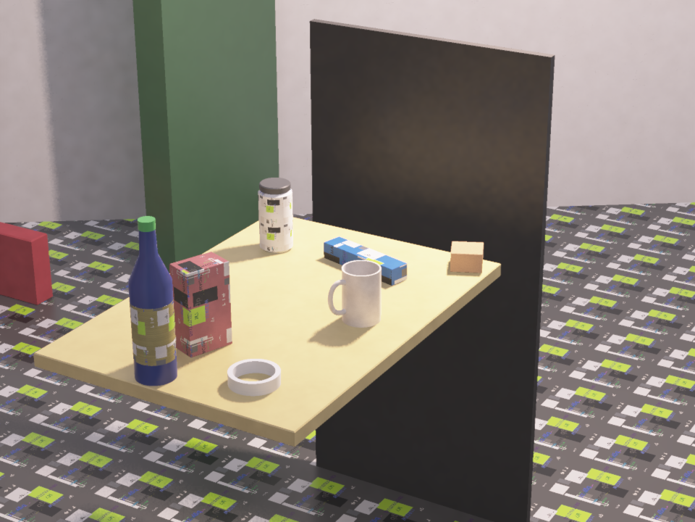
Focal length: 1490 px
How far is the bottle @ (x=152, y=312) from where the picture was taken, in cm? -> 257
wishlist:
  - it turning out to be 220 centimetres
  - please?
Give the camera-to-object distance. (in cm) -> 257
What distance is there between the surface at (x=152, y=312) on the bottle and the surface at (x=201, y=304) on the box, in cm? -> 15
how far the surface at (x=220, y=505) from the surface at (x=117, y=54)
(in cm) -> 202
